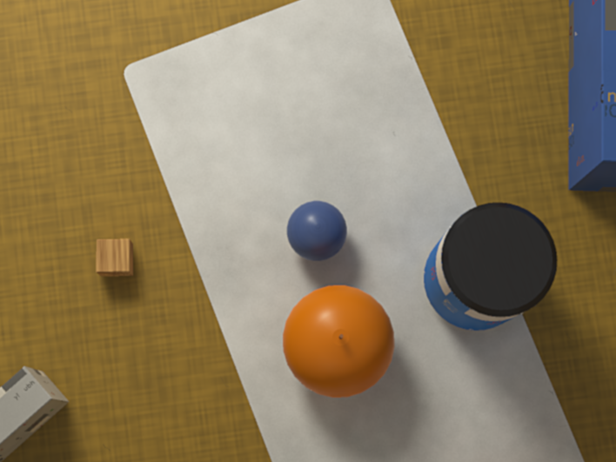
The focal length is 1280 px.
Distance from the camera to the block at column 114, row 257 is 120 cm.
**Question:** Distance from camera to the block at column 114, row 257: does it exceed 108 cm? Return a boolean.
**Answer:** true

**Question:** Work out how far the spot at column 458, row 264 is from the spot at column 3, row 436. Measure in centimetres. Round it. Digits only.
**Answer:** 42

